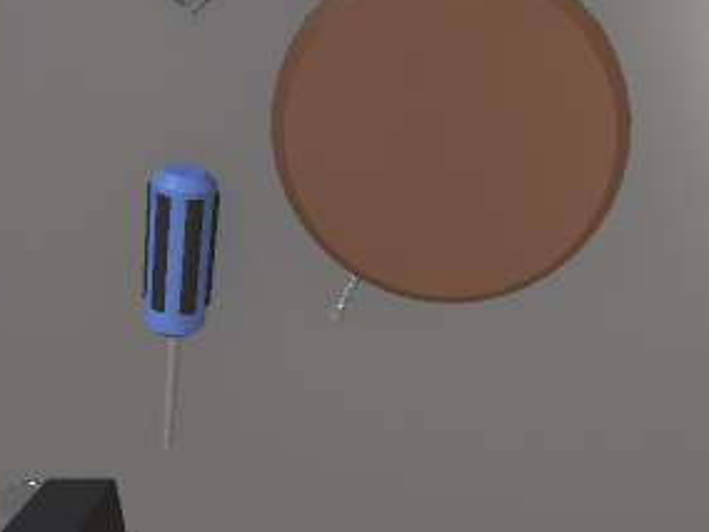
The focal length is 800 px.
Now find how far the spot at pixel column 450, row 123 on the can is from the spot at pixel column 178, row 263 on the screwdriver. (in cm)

8.9

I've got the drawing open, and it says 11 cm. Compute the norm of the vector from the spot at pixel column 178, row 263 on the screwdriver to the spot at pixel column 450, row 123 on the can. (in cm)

11

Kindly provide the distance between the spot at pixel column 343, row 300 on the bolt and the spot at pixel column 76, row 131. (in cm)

10.9

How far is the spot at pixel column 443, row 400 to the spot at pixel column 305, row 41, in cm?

15.5

